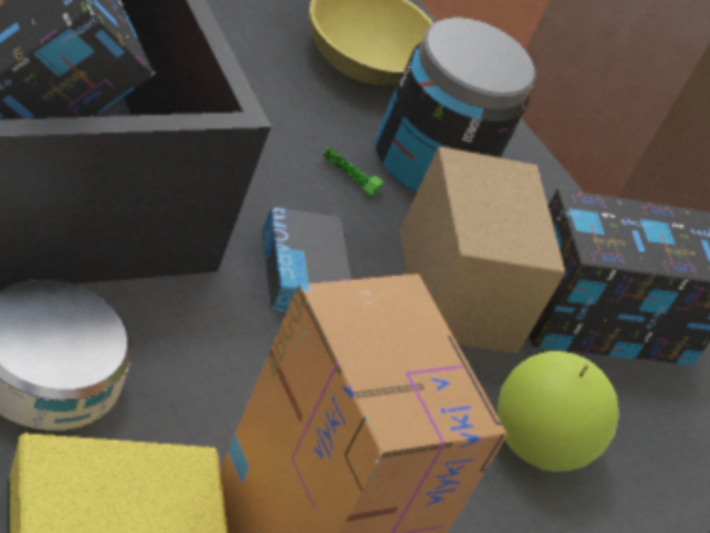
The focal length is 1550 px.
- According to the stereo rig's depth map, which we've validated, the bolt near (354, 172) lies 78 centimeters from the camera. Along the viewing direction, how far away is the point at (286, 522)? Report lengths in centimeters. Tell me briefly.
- The distance from the camera to the point at (286, 522) is 55.5 centimeters.
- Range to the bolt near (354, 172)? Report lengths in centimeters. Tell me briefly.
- The bolt near (354, 172) sits 78 centimeters from the camera.
